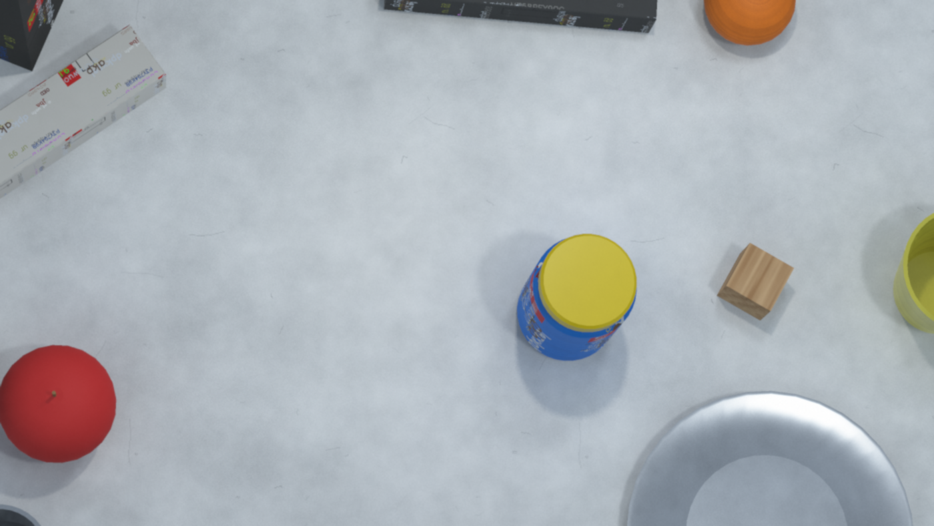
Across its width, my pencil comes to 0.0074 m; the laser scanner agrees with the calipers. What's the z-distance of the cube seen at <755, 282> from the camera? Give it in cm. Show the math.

Actual size ≈ 3.8 cm
Edge pixels: (732, 268), (779, 295)
Apparent size = √((779 - 732)² + (295 - 268)²) = 54 px
Focal length ≈ 2730 px
Distance from the camera = focal length · actual size / apparent size = 2730 · 3.8 / 54 = 192.1 cm
